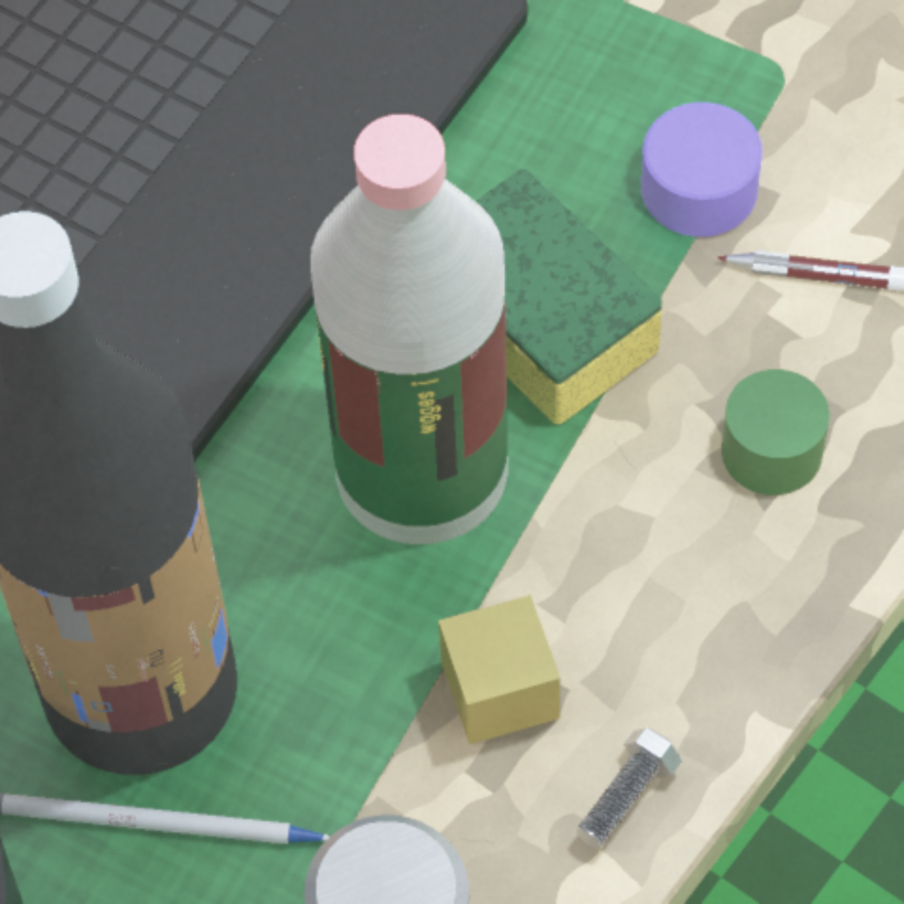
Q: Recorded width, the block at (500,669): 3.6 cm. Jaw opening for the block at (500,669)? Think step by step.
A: Real size = 3.6 cm (given)
So the width is 3.6 cm.
